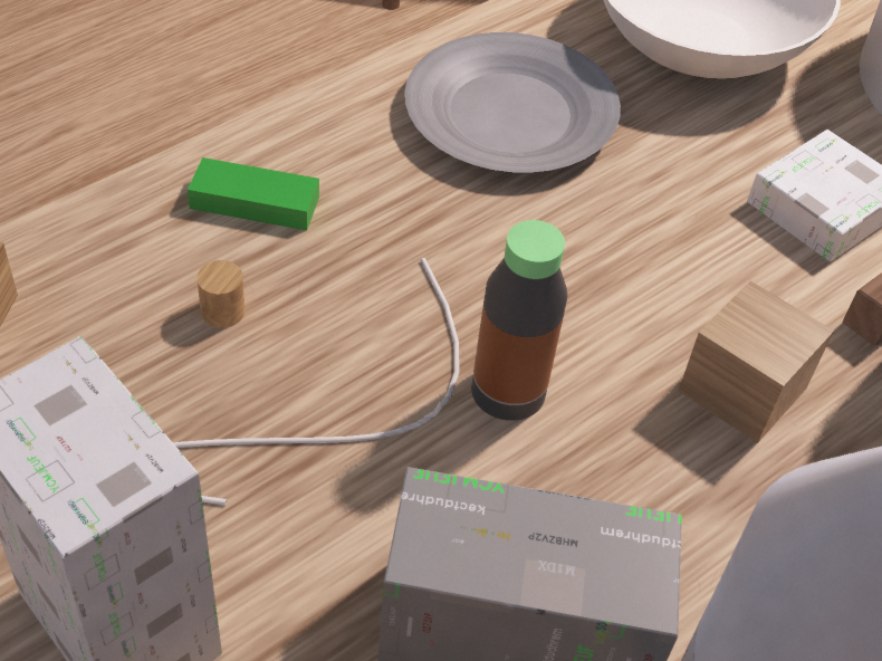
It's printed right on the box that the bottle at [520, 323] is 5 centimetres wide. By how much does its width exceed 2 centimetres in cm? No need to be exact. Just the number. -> 3
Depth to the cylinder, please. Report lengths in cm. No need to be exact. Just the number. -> 90
